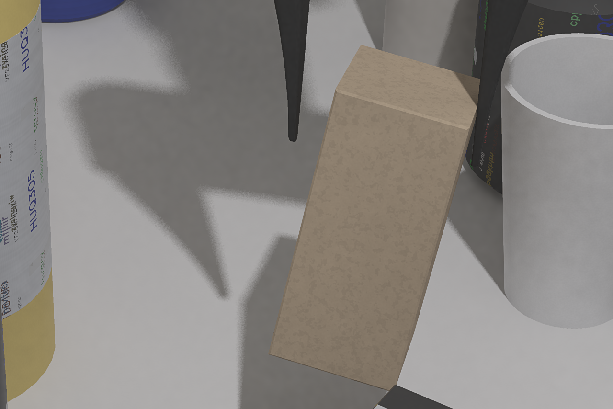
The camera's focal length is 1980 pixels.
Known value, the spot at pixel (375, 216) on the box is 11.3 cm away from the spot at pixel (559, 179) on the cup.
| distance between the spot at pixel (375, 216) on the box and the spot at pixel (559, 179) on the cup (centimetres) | 11.3 |
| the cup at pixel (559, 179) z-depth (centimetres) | 76 |
